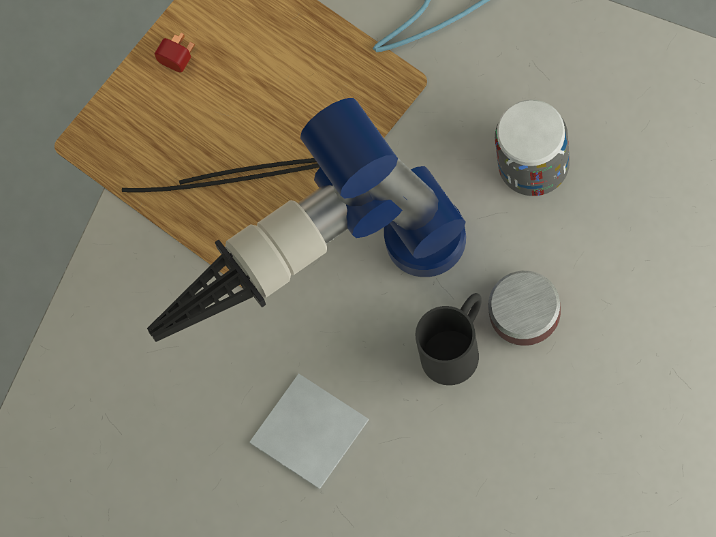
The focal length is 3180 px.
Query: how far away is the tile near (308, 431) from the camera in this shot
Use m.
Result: In camera coordinates, the tile near (308, 431) has a depth of 3.76 m.
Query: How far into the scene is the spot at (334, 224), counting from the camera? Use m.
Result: The camera sees the spot at (334, 224) at a depth of 3.57 m.
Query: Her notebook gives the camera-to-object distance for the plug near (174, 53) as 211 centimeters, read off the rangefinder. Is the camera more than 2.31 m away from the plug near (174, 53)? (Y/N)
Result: N
